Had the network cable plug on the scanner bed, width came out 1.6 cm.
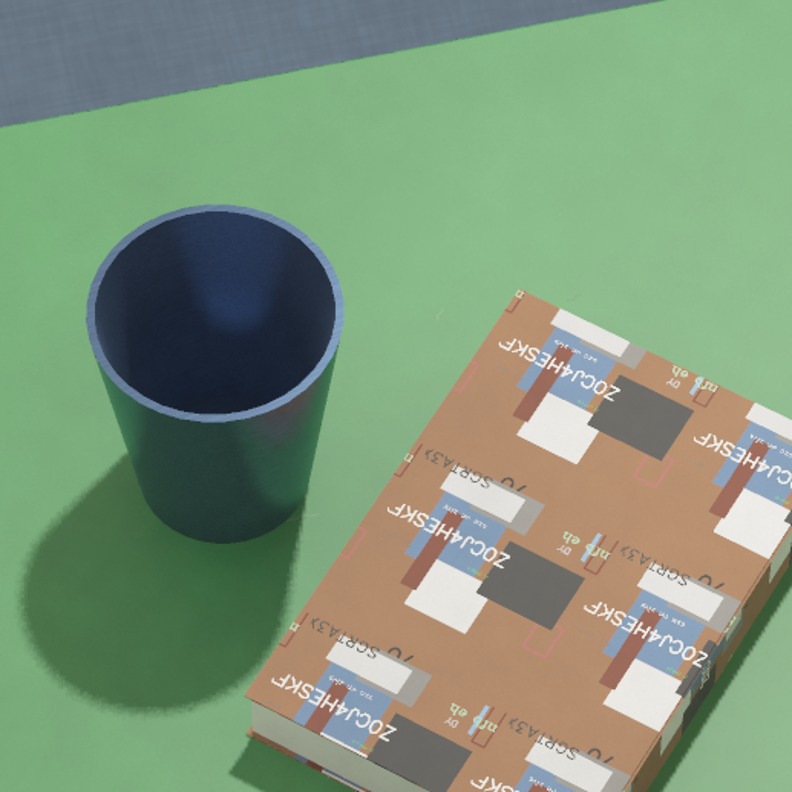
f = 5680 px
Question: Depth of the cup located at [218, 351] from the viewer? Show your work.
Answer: True span ≈ 8.7 cm
Edges: (114, 409), (340, 330)
Span in pixels = √((340 - 114)² + (409 - 330)²) = 239 px
Distance = focal length · true span / span in pixels = 5680 · 8.7 / 239 = 206.8 cm
